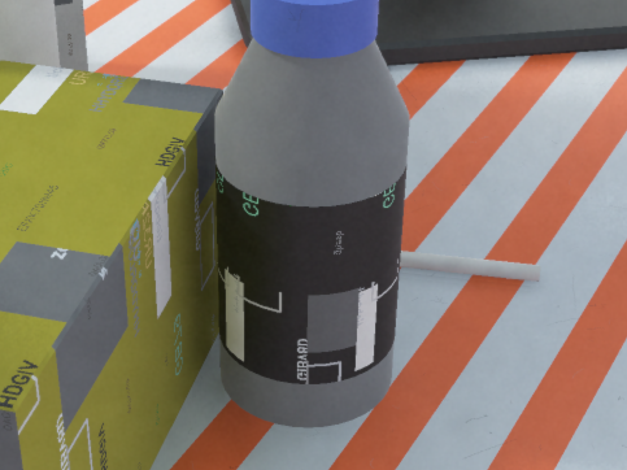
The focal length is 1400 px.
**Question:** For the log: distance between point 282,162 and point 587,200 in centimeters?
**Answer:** 17.4 centimetres.

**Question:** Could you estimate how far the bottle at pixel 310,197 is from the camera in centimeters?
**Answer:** 33.3 centimetres.

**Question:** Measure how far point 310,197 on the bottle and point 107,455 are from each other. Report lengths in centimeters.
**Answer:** 7.7 centimetres.

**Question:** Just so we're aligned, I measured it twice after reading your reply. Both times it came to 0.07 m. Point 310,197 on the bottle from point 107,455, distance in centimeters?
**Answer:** 7 centimetres.

